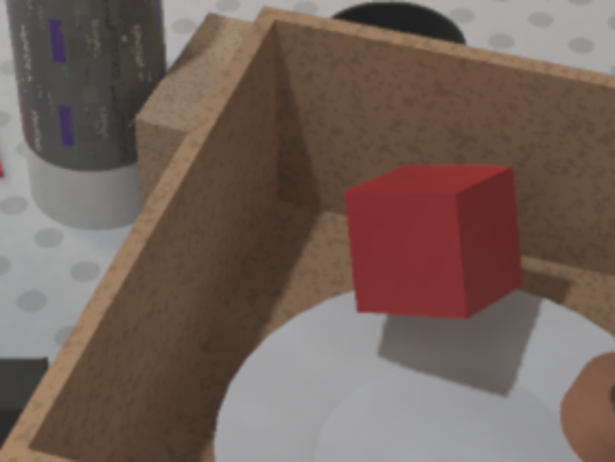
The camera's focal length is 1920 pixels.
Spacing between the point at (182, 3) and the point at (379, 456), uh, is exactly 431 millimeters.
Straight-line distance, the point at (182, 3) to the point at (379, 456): 431 millimeters.
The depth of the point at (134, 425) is 992 millimeters.
